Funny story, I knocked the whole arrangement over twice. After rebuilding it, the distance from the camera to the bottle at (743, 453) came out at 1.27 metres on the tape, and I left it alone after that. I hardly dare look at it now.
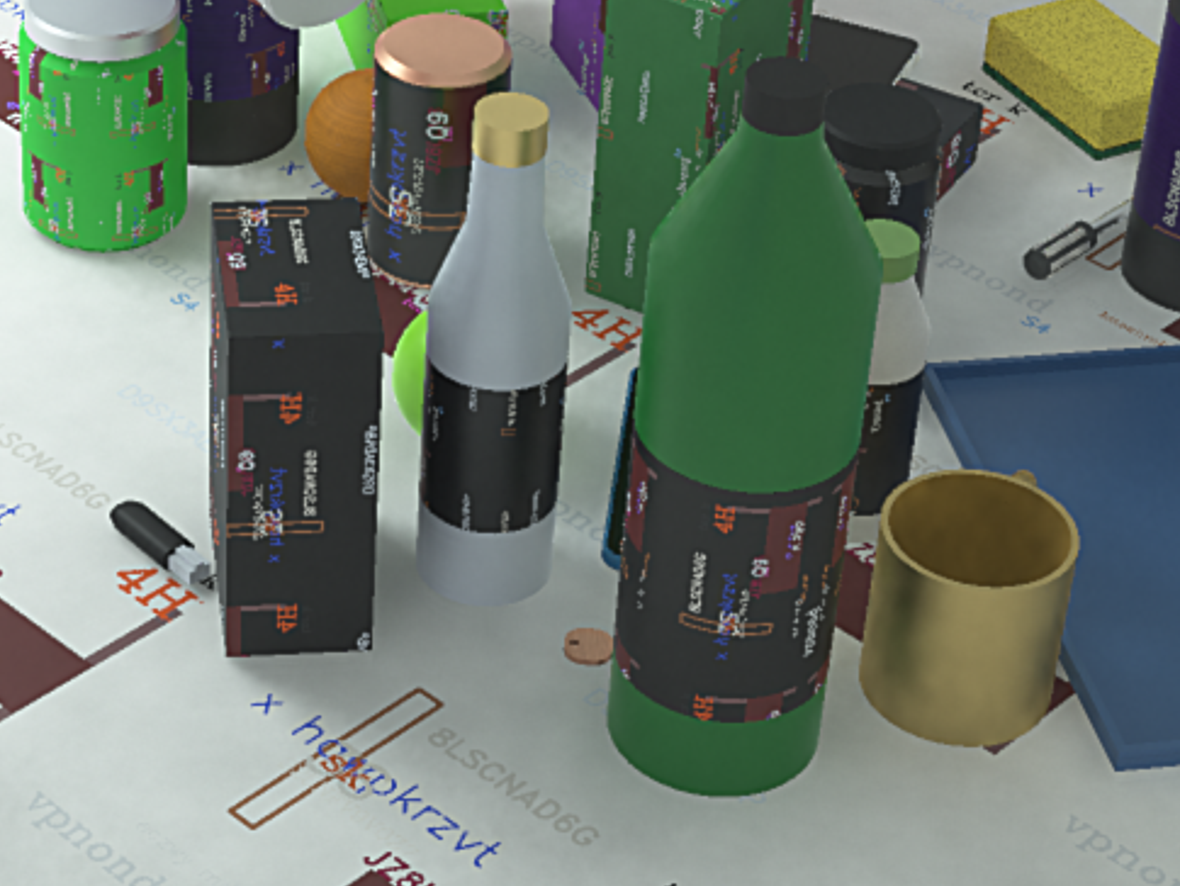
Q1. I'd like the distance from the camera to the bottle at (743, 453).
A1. Relative to the camera, the bottle at (743, 453) sits at a depth of 1.27 metres.

